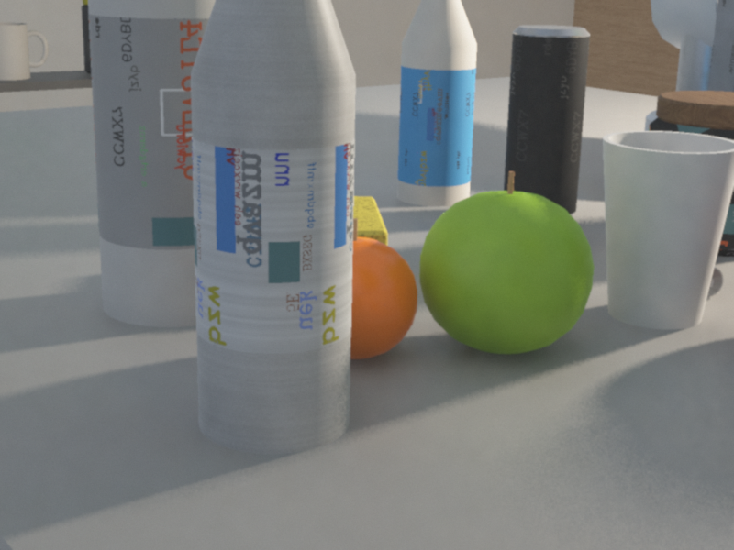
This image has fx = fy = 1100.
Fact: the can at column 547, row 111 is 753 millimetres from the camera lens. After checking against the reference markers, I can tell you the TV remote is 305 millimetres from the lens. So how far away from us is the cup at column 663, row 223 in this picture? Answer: approximately 538 millimetres
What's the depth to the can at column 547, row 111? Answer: 753 millimetres
